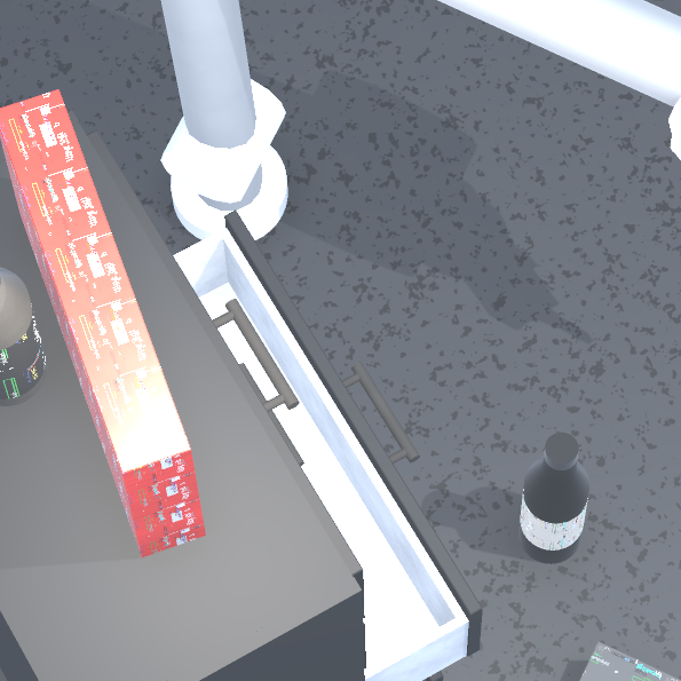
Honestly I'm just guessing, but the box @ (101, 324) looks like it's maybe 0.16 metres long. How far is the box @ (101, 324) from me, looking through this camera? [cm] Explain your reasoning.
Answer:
True span ≈ 35.3 cm
Edge pixels: (23, 101), (180, 543)
Apparent span = sqrt((180 - 23)^2 + (543 - 101)^2) = 469 px
Focal length ≈ 3070 px
Depth = focal length * true span / apparent span = 3070 * 35.3 / 469 = 231.1 cm
